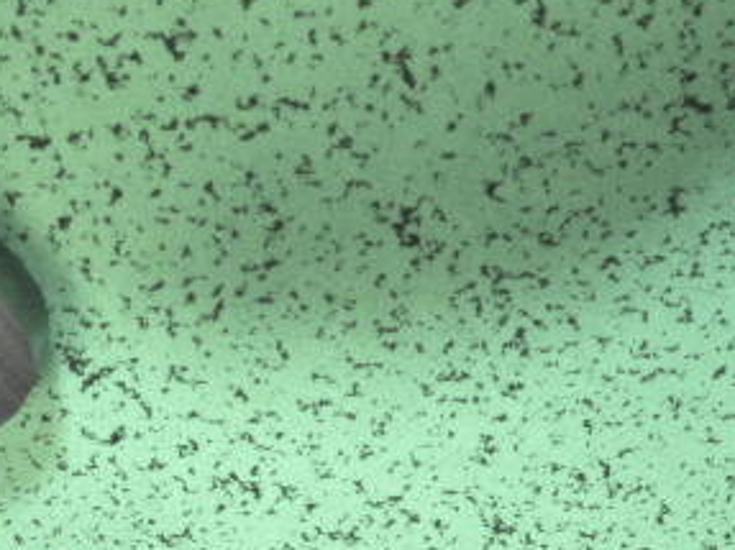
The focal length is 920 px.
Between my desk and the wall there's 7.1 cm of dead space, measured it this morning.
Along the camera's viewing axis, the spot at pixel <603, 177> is 13.7 cm out.
